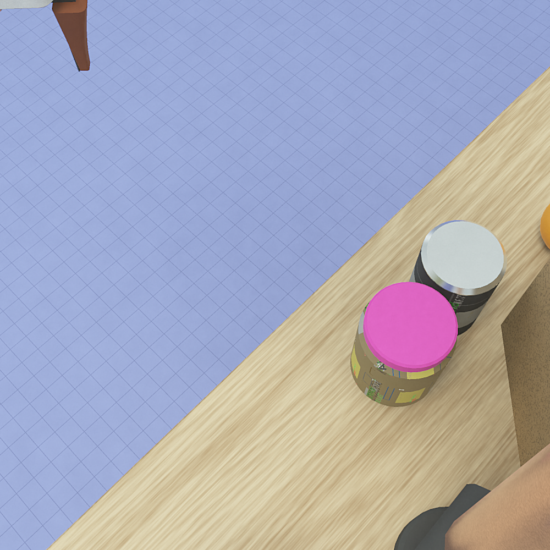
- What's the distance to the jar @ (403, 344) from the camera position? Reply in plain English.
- 562 mm, roughly.
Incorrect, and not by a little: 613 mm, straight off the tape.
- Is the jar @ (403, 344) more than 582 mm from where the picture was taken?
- yes
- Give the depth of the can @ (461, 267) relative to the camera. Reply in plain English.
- That's 647 mm.
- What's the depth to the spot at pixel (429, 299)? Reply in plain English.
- 632 mm.
